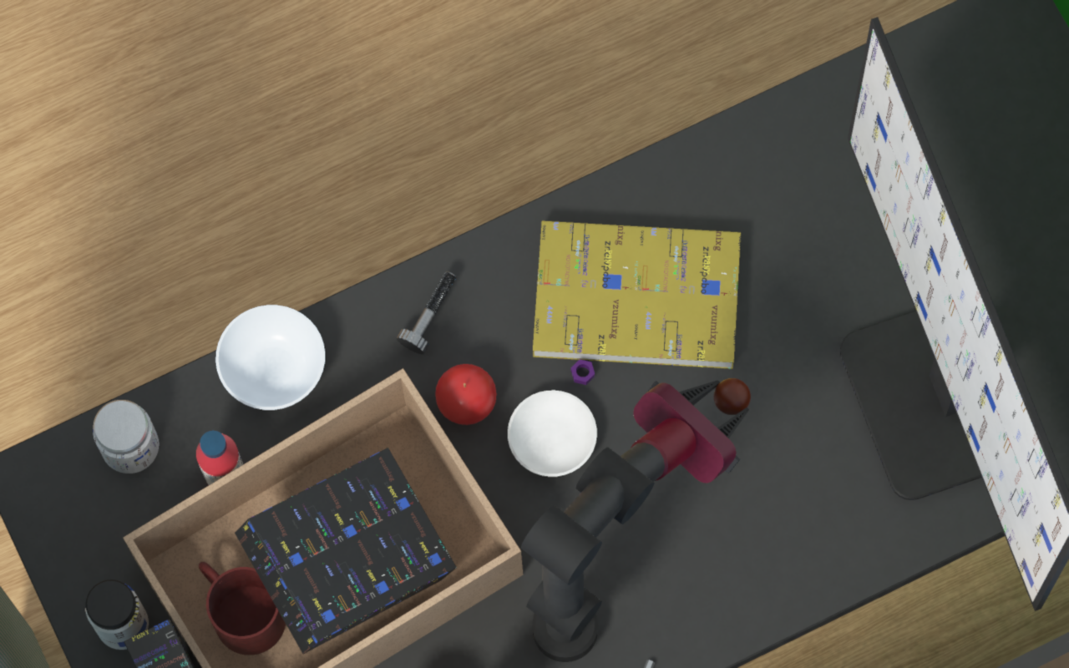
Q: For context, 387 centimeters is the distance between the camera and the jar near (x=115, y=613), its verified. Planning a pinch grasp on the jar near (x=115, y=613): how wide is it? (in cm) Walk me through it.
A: Distance = 387.0 cm, as given
Opposite edges: (93, 628), (138, 599)
Span in pixels = sqrt((138 - 93)**2 + (628 - 599)**2) = 54 px
Focal length ~ 3500 px
Physical span = distance * span in pixels / focal length = 387.0 * 54 / 3500 = 6.0 cm
